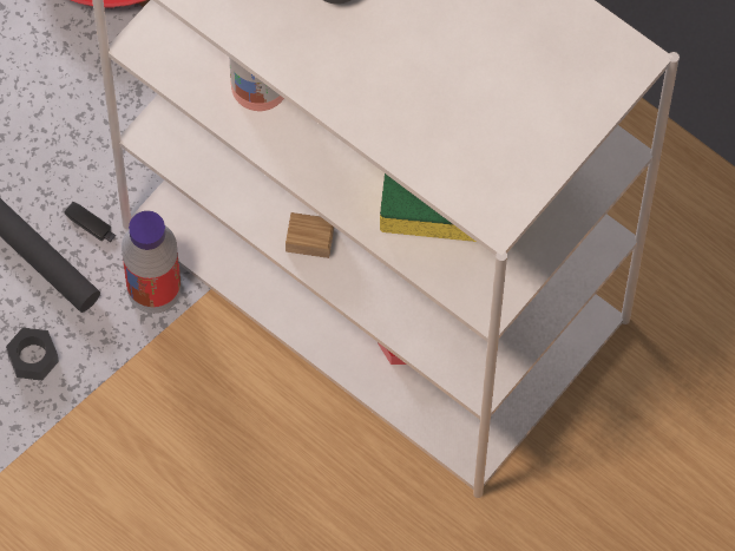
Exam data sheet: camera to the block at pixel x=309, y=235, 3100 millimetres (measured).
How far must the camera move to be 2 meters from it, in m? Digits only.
1.1

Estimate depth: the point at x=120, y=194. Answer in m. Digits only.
3.25

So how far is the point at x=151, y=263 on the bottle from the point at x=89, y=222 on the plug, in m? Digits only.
0.14

